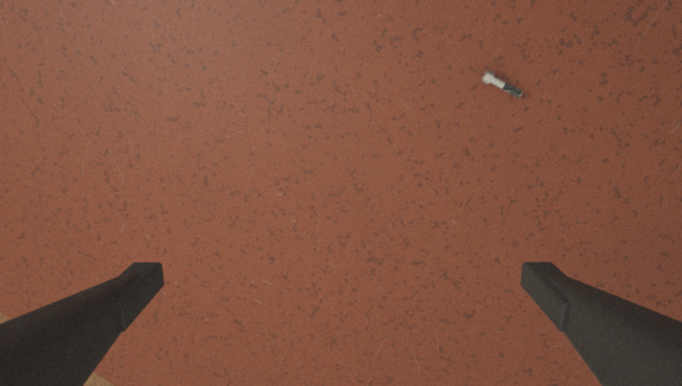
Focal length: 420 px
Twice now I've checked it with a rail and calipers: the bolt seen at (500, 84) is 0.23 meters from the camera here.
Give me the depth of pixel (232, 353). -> 0.341 meters.
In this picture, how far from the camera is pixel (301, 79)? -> 0.258 meters.
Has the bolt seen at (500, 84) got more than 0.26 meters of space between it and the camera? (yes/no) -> No.
